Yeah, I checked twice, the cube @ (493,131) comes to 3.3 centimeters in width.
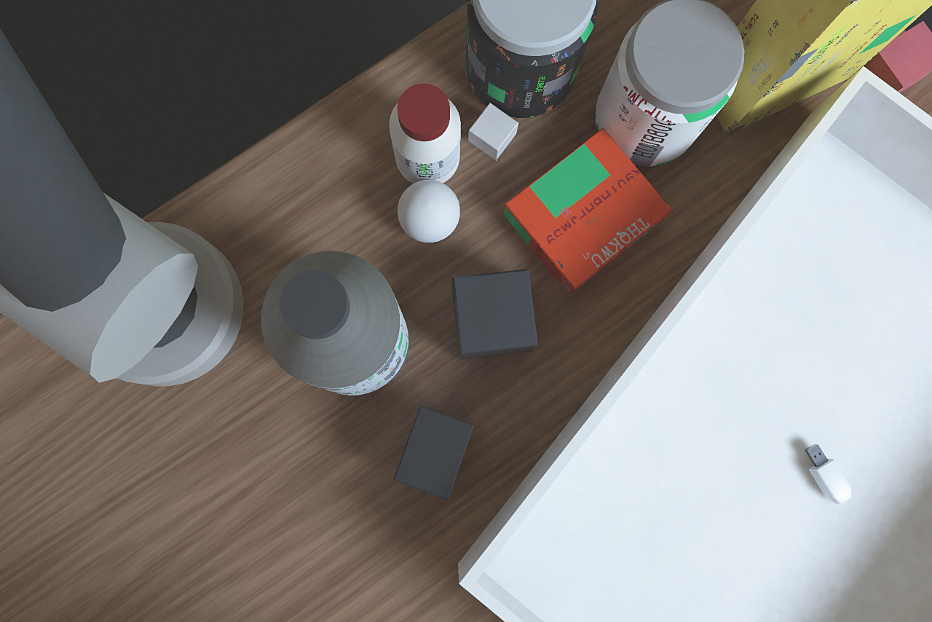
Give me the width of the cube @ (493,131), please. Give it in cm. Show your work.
Physical size ≈ 3.3 cm (given)
Answer: 3.3 cm
